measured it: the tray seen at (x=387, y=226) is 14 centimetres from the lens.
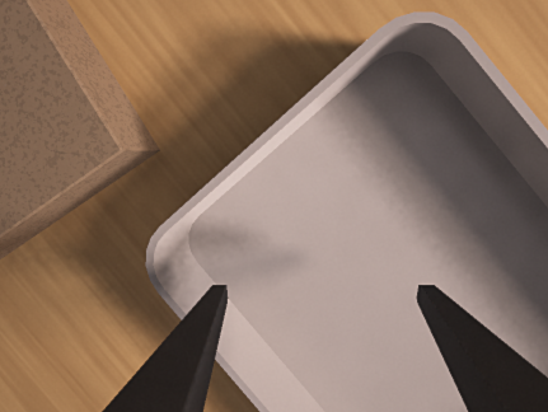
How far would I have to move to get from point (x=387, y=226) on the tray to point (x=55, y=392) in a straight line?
Approximately 19 centimetres.
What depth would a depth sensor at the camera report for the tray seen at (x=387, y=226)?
14 centimetres.
